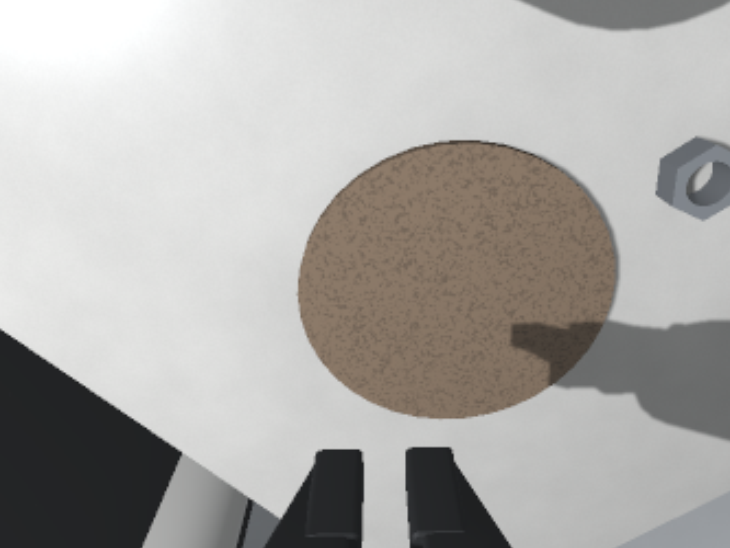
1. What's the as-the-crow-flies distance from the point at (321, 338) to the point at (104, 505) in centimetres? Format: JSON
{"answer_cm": 32}
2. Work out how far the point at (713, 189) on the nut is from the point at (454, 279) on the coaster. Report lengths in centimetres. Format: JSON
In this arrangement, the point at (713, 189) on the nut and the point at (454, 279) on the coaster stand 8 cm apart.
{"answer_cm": 8}
